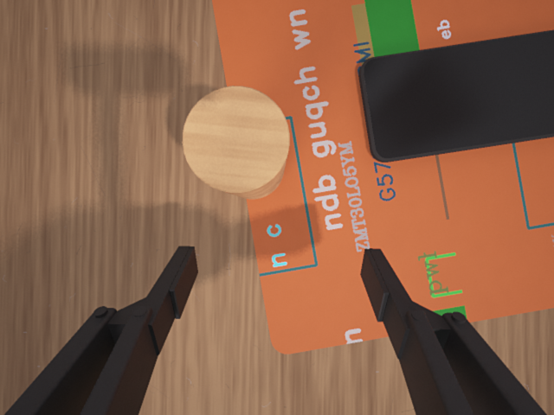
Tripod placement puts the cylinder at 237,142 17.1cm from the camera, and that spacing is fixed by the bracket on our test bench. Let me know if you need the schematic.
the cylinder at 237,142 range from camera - 17.1cm
